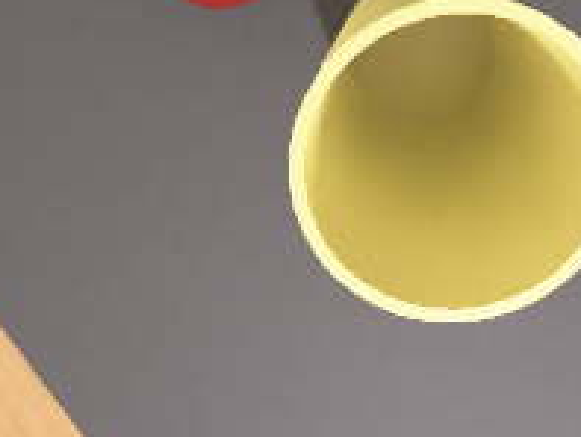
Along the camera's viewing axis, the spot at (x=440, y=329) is 356 mm out.
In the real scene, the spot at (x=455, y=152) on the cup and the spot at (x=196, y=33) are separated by 84 mm, point to point.
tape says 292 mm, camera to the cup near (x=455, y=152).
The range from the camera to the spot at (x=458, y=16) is 302 mm.
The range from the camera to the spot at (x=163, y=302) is 340 mm.
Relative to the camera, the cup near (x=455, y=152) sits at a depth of 292 mm.
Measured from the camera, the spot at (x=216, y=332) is 343 mm away.
